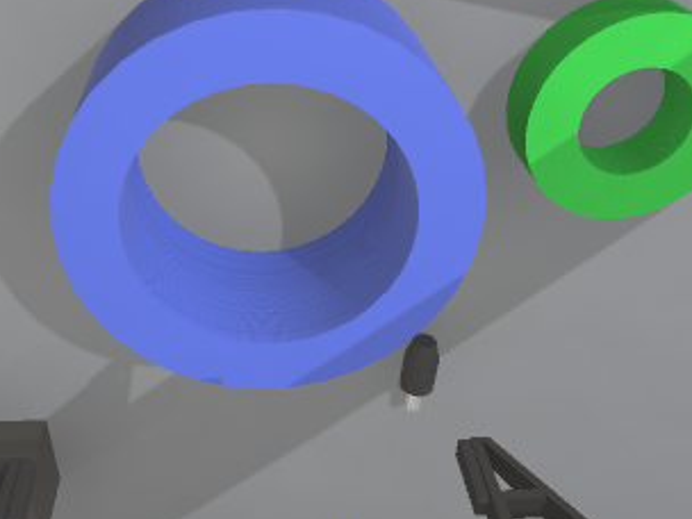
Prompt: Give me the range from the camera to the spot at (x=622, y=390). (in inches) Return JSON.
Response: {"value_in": 12.4}

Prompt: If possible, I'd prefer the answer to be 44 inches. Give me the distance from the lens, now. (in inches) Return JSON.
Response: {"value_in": 12.4}

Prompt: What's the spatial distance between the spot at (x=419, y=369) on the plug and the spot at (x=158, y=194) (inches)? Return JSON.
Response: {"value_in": 4.3}

